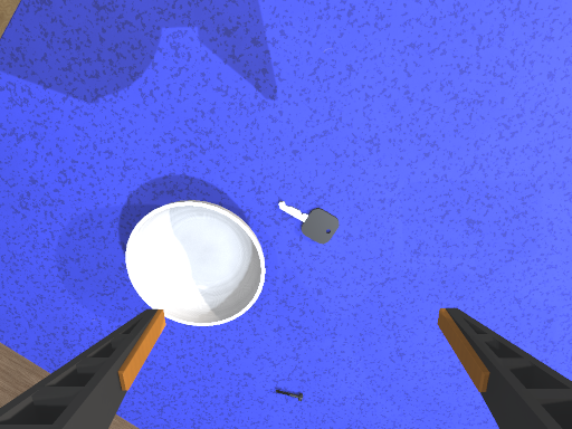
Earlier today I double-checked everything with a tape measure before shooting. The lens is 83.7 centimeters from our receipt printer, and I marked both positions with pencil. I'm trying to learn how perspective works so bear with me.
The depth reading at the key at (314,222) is 29.3 centimeters.
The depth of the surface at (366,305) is 32.3 centimeters.
